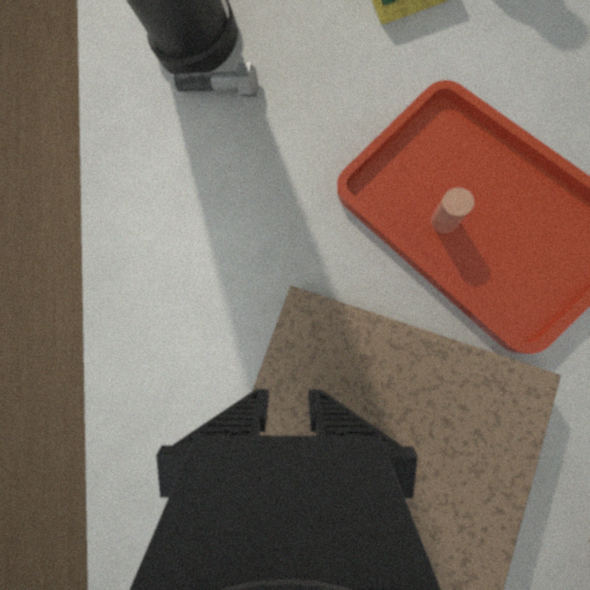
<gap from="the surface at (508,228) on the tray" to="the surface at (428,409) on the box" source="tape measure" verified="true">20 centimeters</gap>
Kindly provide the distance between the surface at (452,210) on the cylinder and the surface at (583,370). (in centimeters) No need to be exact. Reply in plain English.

A string stretched from the surface at (452,210) on the cylinder to the surface at (583,370) would measure 19 centimeters.

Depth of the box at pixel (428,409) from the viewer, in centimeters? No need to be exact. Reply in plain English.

The range from the camera to the box at pixel (428,409) is 30 centimeters.

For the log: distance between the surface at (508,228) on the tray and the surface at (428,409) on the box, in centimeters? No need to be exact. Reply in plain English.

The straight-line distance between the surface at (508,228) on the tray and the surface at (428,409) on the box is 20 centimeters.

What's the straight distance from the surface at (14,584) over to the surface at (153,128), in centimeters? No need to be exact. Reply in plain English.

Straight-line distance, the surface at (14,584) to the surface at (153,128): 183 centimeters.

